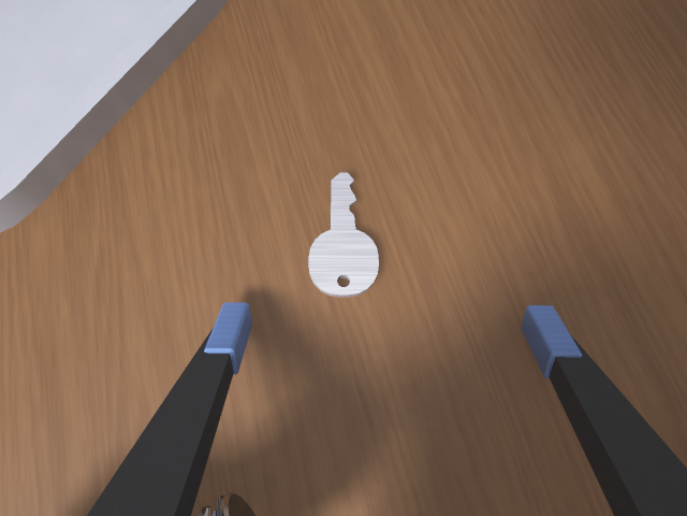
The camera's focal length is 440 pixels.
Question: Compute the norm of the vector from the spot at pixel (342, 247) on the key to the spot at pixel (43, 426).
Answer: around 10.2 cm

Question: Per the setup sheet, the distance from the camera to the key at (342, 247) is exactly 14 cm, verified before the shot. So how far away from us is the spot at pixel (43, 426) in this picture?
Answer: around 12.5 cm

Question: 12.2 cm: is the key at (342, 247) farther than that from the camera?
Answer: yes

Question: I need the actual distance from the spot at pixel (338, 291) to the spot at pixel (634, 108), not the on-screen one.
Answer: around 12.8 cm

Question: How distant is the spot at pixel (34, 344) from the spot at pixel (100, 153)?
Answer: around 6.7 cm

